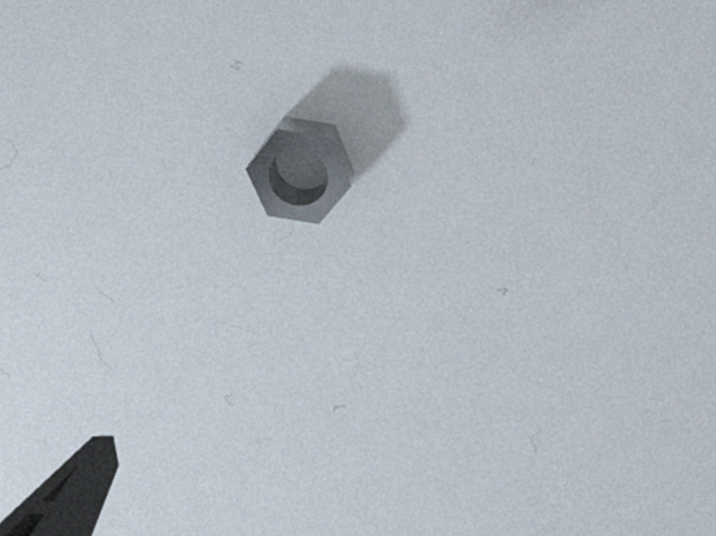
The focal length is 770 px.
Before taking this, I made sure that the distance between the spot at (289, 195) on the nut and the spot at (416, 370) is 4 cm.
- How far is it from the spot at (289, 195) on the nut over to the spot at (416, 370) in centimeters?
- 4 centimeters
